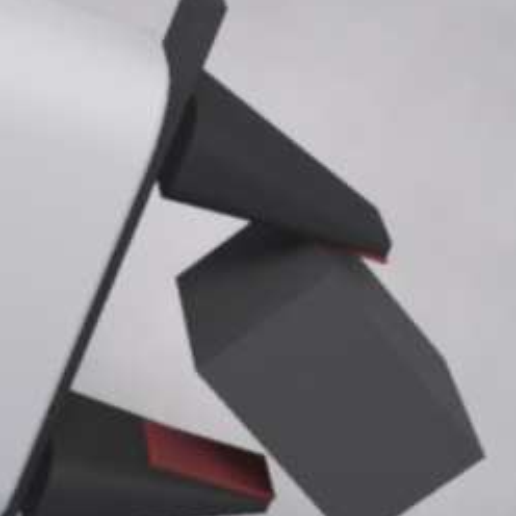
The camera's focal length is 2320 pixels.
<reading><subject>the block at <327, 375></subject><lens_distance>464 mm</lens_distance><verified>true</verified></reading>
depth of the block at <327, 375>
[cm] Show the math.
Depth ≈ 46.4 cm (given)
So the depth is 46.4 cm.
